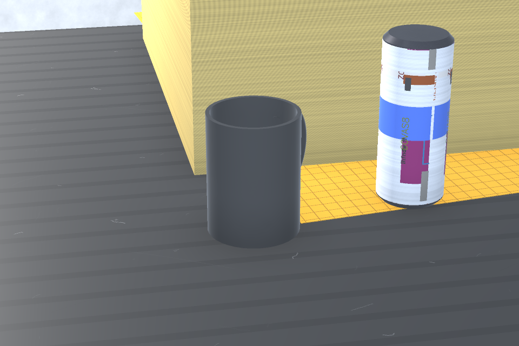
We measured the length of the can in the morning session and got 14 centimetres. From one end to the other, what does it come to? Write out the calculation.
Real span ≈ 14.0 cm, as given
There's nothing to calculate: the length is 14.0 cm.
